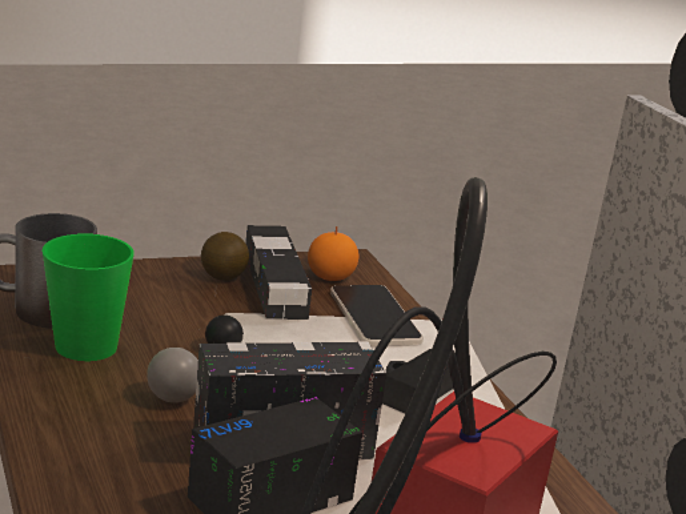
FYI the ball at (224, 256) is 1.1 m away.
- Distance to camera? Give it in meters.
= 1.1
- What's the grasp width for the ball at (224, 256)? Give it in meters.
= 0.04
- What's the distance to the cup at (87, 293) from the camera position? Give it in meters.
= 0.94
